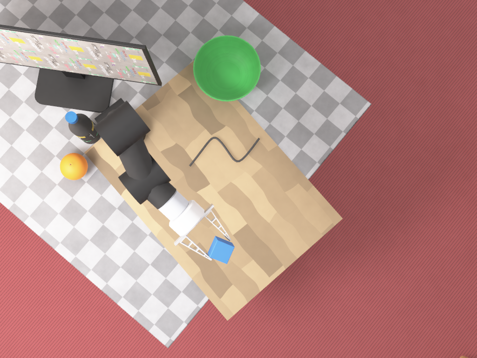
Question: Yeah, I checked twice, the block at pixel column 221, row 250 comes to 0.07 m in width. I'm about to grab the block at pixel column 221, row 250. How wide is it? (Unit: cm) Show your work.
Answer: Real span = 7.0 cm (as stated)
There's nothing to calculate: the width is 7.0 cm.
